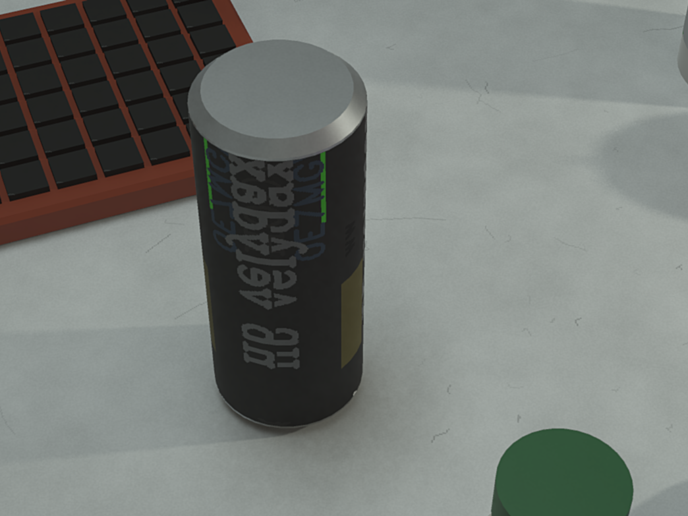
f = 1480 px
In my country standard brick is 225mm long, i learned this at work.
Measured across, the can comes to 51mm.
